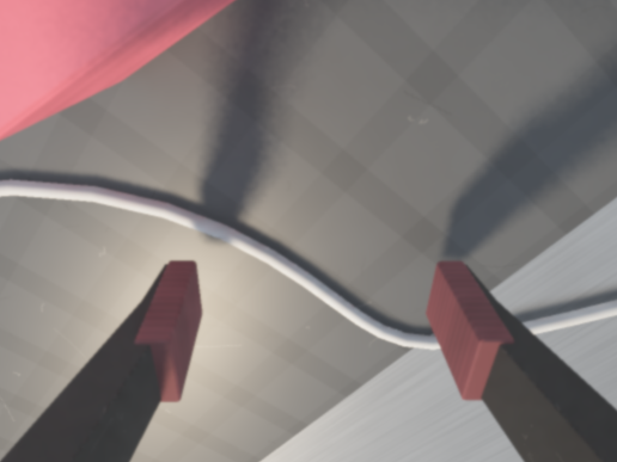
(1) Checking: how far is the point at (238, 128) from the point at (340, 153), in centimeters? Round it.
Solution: 3cm
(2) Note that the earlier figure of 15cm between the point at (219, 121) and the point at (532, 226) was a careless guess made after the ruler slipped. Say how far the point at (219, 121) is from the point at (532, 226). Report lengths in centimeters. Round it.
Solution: 10cm
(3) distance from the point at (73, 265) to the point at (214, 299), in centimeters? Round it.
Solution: 5cm
